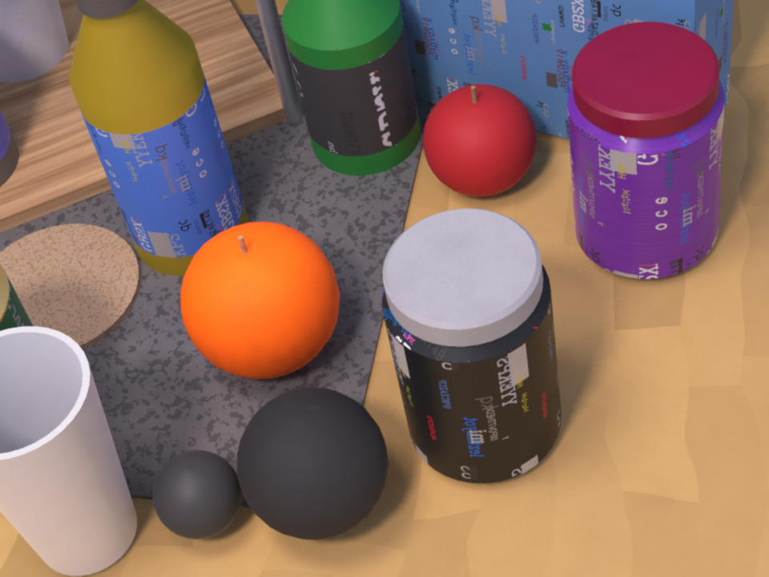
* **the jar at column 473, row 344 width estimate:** 0.07 metres
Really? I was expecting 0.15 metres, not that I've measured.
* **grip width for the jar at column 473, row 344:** 0.07 metres
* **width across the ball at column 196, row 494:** 0.04 metres
